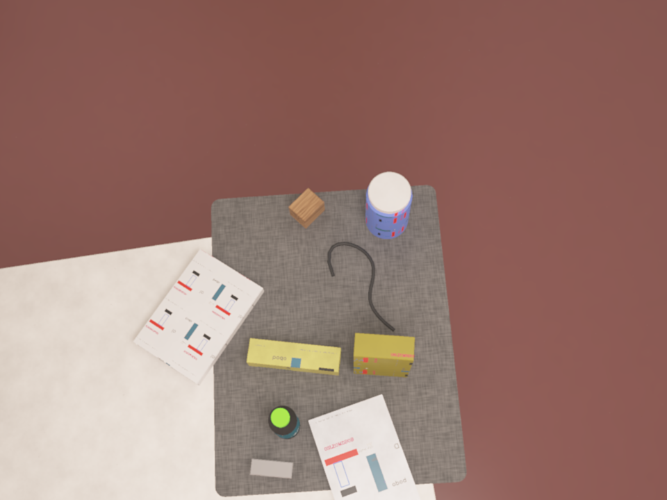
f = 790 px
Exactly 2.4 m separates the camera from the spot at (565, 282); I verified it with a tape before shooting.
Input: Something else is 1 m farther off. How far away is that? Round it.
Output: 3.4 m.
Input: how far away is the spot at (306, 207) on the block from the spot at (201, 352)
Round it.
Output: Approx. 0.3 m.
